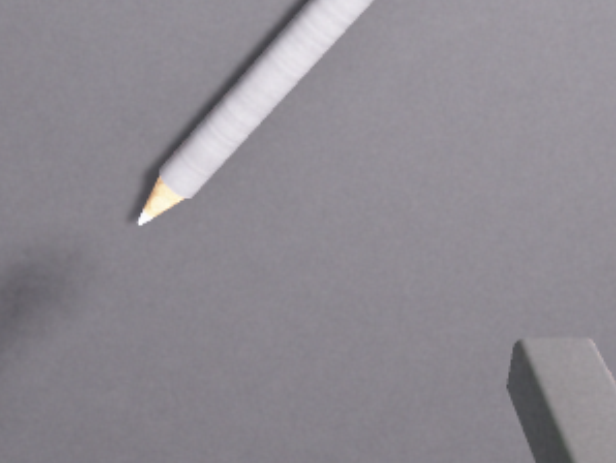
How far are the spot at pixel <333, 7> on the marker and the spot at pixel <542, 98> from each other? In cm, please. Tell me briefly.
About 6.8 cm.

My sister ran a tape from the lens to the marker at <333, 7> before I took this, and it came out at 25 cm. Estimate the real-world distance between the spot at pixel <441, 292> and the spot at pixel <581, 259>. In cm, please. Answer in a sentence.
It comes to 4.6 cm.

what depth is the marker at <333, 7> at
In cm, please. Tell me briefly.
Using the given value, 25 cm.

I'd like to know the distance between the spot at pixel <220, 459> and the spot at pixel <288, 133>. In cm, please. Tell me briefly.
14 cm

